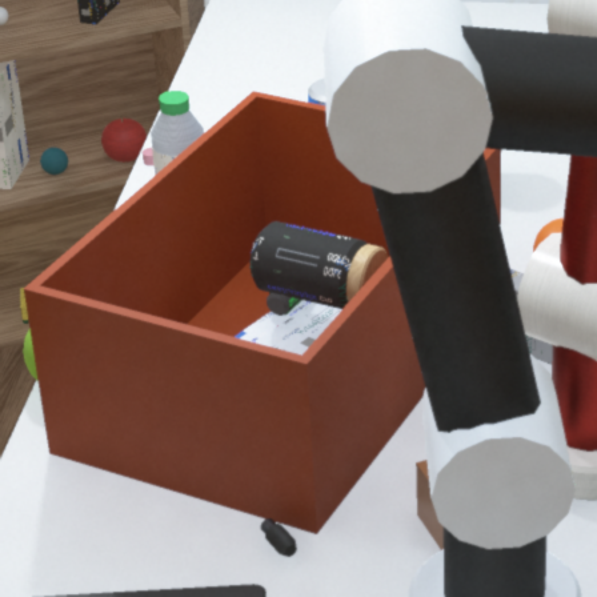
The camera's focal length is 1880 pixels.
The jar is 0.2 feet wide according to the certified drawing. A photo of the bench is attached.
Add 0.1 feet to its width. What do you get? 0.3 feet
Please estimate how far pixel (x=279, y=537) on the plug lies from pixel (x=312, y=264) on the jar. 0.8 feet
